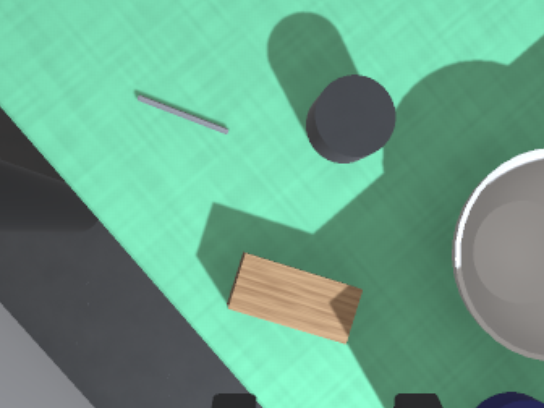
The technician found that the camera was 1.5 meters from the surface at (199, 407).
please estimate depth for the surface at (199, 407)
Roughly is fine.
The depth is 1.5 meters.

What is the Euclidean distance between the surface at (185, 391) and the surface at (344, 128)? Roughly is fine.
1.23 meters

